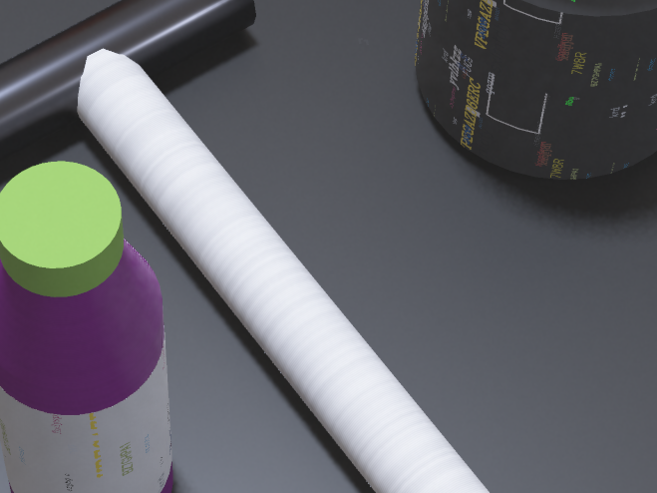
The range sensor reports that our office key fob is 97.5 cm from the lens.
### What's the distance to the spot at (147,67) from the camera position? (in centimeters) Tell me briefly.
Roughly 70.6 cm.

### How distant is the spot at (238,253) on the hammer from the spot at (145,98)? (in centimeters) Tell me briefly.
About 6.3 cm, straight-line.

